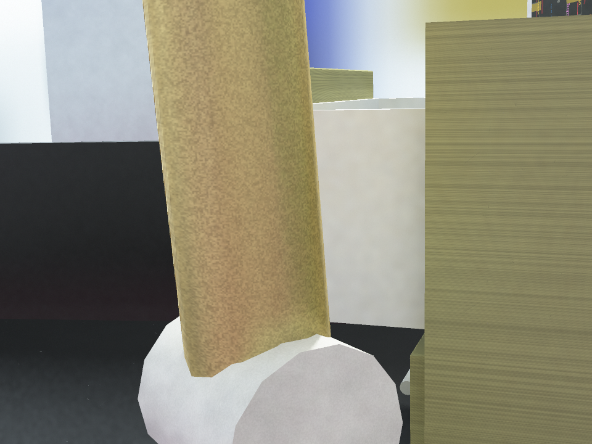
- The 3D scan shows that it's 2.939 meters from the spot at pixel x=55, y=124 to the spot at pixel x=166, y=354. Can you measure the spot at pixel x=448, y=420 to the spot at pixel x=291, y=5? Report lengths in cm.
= 23.9
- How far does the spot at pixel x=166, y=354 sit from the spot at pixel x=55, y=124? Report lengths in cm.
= 293.9
